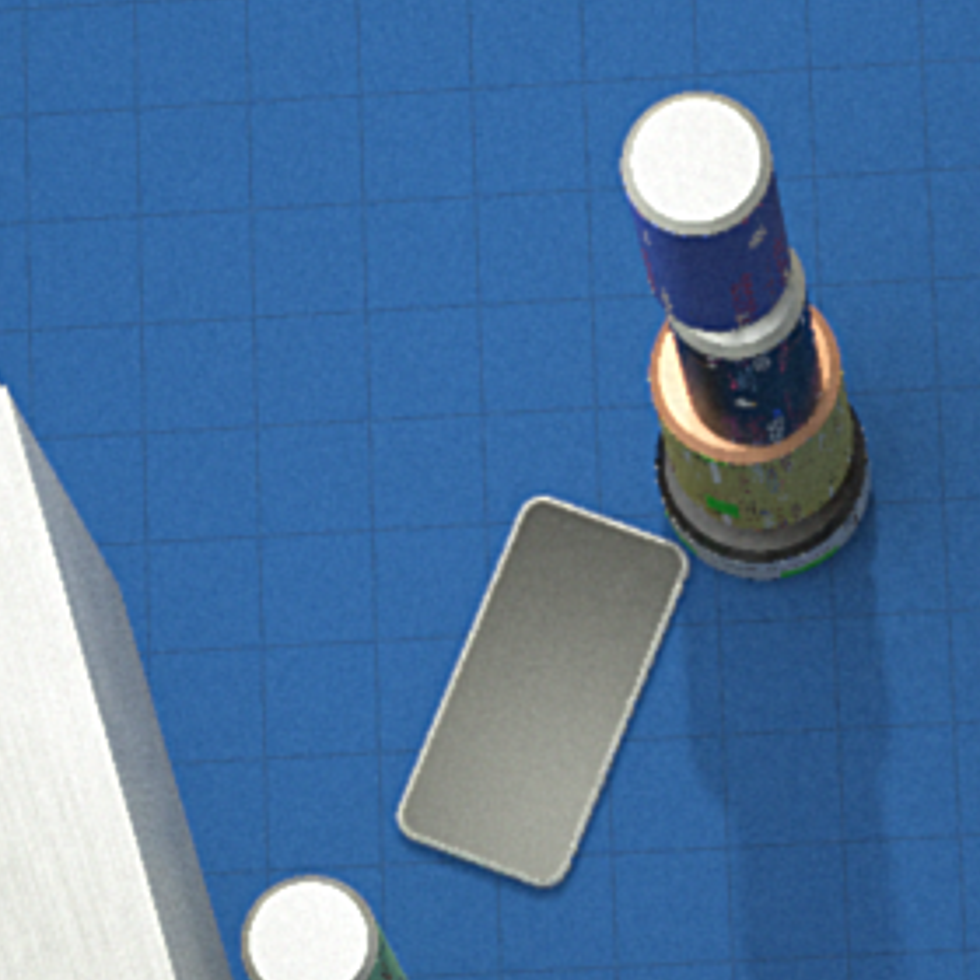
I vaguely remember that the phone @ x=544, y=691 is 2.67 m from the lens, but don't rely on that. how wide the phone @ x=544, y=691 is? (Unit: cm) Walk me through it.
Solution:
Depth: about 307.3 cm
Edges: (462, 659), (625, 724)
Size in the image = sqrt((625 - 462)^2 + (724 - 659)^2) = 175 px
Focal length: about 7650 px
Physical size = depth * size in the image / focal length = 307.3 * 175 / 7650 = 7.0 cm
